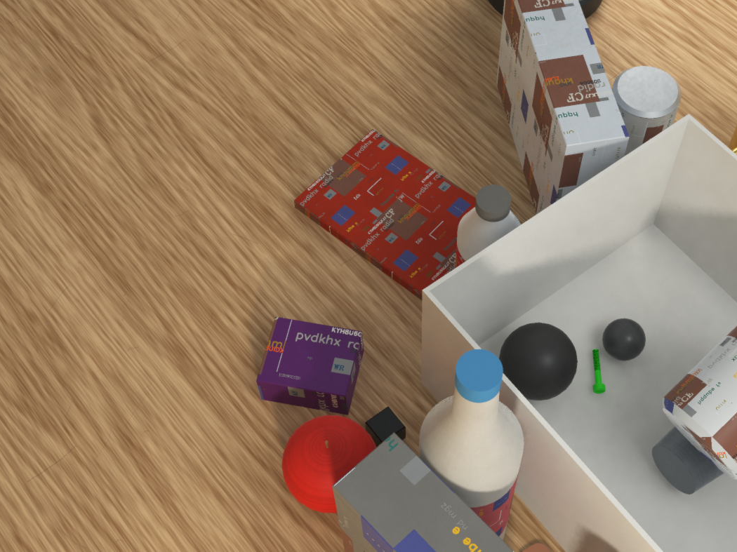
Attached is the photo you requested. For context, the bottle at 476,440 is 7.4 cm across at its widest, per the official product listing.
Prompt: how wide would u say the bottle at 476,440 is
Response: 7.4 cm

